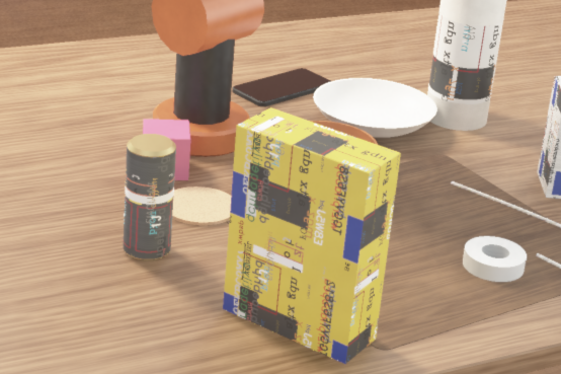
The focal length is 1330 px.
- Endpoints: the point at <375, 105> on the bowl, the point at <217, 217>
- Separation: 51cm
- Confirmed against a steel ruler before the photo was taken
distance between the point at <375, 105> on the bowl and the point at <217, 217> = 51cm
